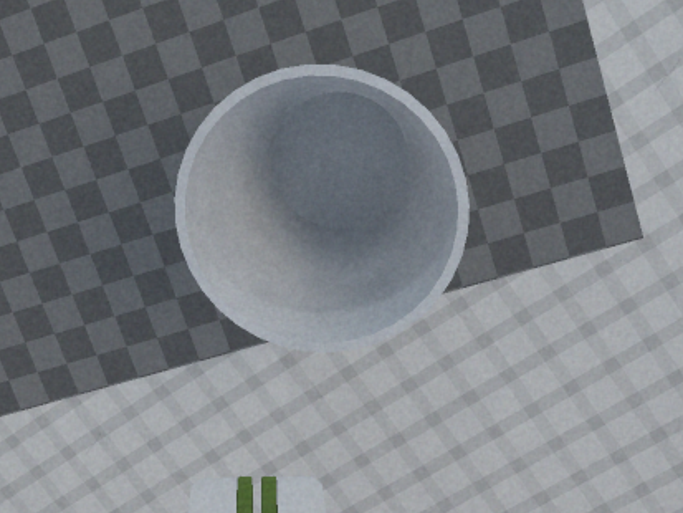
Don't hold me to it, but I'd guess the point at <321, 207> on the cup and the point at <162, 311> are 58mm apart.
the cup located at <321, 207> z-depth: 338mm
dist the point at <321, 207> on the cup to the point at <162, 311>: 80mm
